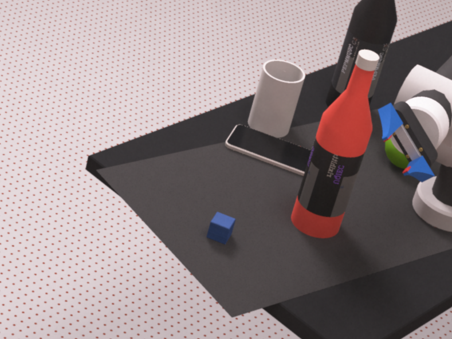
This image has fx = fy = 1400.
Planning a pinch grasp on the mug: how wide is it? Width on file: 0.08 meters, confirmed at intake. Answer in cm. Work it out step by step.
True size ≈ 8.0 cm (as stated)
So the width is 8.0 cm.
